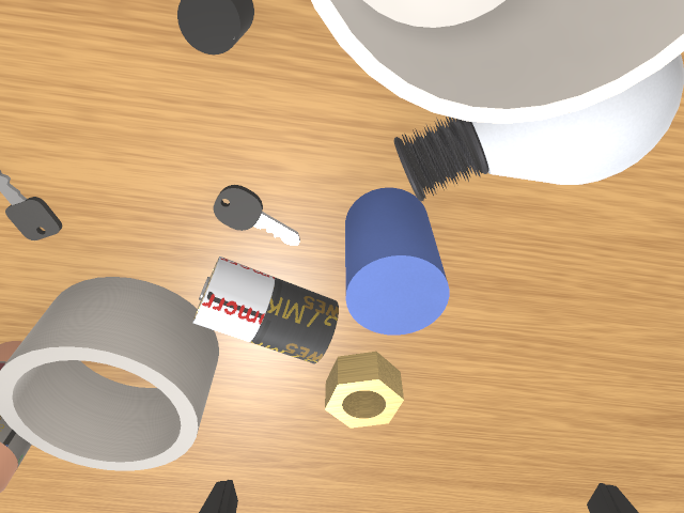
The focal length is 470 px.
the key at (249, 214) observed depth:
212 mm
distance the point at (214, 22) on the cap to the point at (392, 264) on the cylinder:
96 mm
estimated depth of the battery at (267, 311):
211 mm
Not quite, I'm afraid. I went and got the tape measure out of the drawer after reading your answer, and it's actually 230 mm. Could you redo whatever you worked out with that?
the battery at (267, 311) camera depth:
230 mm
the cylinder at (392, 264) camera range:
182 mm
